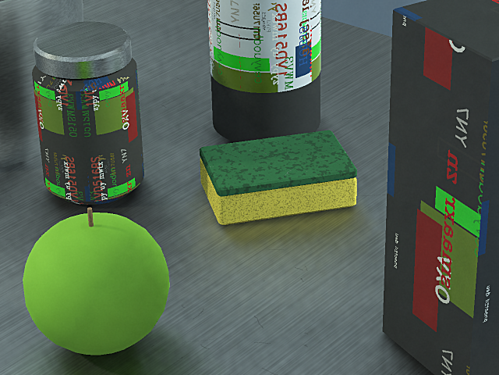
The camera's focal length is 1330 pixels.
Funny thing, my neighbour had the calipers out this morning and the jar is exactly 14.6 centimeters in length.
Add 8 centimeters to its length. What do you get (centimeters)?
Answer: 22.6 centimeters.
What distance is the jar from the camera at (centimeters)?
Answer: 102.9 centimeters.
